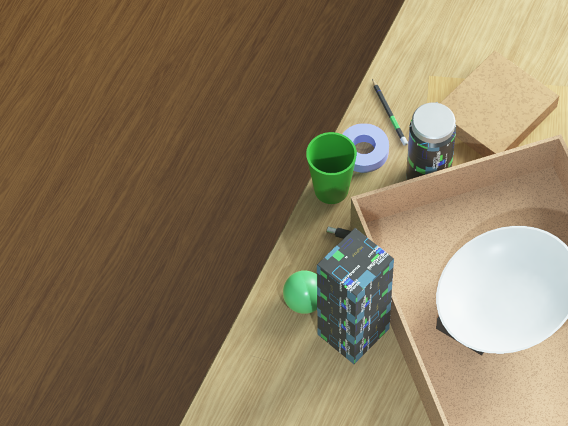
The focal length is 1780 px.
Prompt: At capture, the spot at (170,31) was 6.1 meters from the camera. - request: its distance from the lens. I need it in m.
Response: 6.1 meters.

